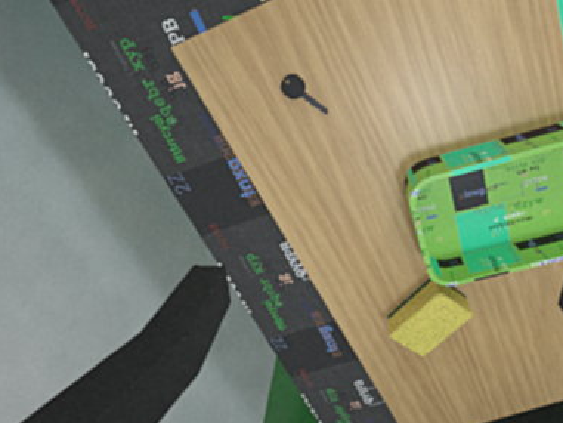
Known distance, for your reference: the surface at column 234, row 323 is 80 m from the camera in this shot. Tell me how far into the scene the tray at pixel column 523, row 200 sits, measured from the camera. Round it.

38 centimeters

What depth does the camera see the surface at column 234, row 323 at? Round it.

That 80 m doesn't fit this picture. I'd estimate 80 centimeters.

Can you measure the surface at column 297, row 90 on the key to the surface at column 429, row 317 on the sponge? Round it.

30 centimeters

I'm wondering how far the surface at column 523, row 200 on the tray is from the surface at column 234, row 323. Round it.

59 centimeters

